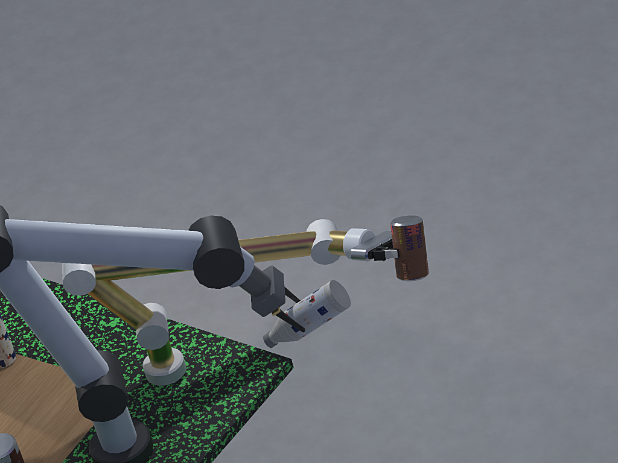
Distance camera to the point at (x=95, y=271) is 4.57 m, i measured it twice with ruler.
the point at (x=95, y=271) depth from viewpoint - 4.57 m
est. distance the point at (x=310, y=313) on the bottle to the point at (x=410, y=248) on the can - 0.32 m
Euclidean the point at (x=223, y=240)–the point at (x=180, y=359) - 0.57 m
